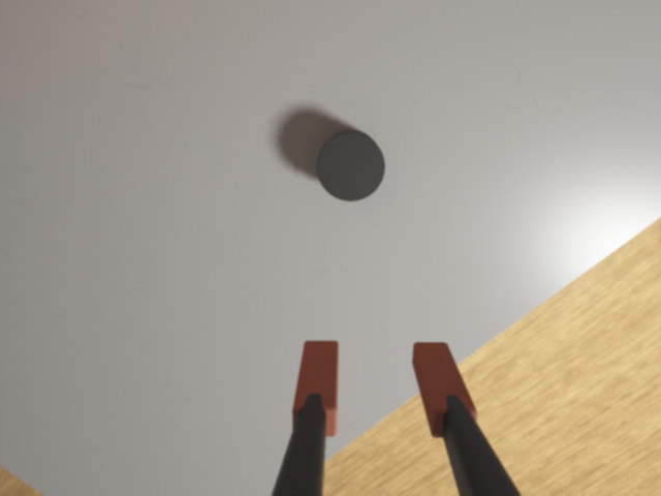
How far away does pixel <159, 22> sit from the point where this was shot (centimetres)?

38.9

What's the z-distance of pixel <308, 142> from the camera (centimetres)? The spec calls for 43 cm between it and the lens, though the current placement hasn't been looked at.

42

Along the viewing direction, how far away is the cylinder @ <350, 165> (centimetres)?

38.5

